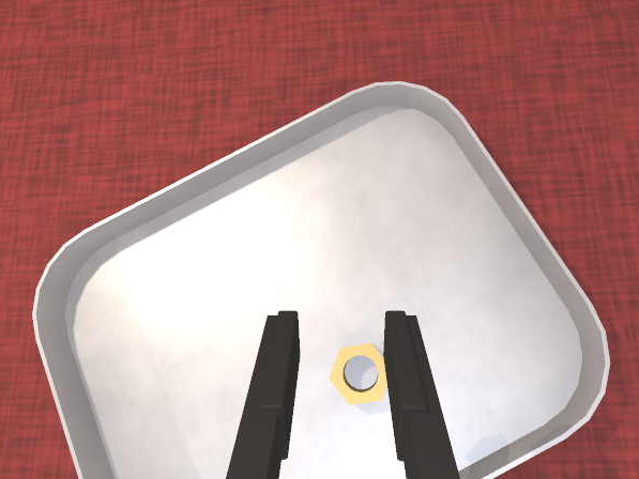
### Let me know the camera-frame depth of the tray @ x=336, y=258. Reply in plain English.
Its depth is about 289 millimeters.

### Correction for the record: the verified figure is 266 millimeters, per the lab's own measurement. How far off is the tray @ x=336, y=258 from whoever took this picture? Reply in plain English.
The answer is 266 millimeters.

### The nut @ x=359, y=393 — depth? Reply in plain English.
232 millimeters from the camera.

